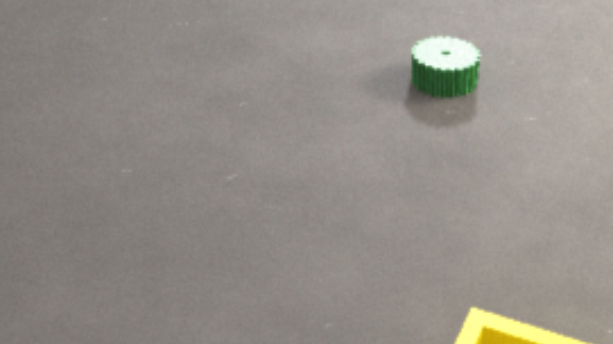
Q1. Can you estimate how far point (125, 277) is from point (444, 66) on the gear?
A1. about 23.1 cm

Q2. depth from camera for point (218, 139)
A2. about 42.7 cm

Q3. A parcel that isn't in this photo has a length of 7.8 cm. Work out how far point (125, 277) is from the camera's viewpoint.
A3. about 34.2 cm

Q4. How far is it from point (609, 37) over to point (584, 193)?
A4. about 20.8 cm

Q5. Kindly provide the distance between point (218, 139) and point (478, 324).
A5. about 22.1 cm

